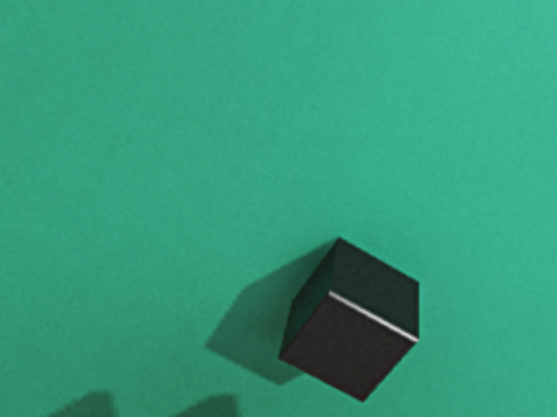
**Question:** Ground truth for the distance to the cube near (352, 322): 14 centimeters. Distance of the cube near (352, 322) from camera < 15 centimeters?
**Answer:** yes

